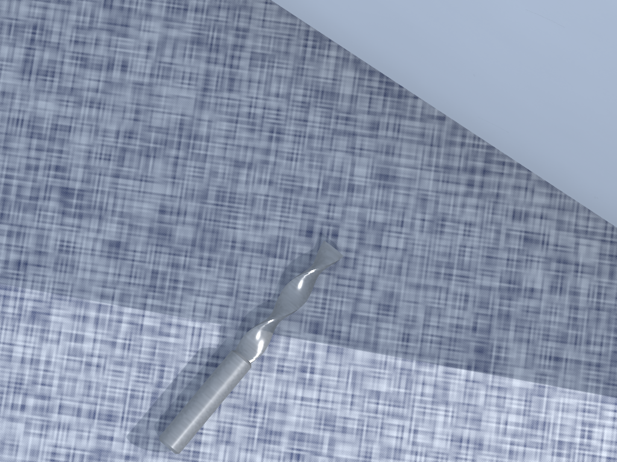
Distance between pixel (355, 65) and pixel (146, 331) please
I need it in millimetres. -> I get 120 mm.
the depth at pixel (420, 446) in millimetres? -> About 643 mm.
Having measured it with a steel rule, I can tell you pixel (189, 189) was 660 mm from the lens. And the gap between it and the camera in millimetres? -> The answer is 660 mm.
